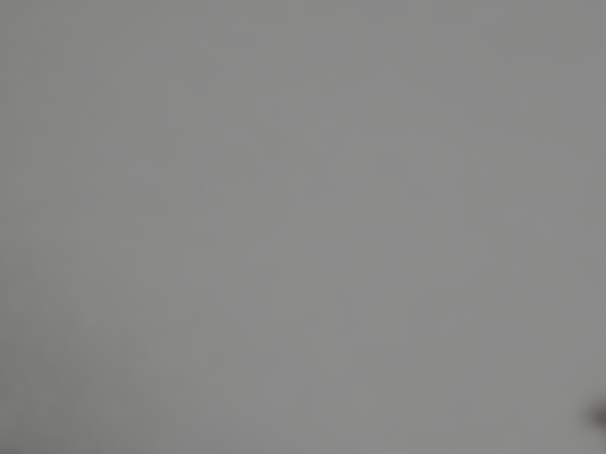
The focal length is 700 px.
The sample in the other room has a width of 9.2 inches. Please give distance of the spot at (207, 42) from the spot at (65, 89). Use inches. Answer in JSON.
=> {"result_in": 2}
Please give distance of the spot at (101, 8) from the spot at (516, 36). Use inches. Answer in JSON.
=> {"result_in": 5.4}
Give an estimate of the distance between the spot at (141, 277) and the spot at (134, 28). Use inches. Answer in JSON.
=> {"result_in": 3.3}
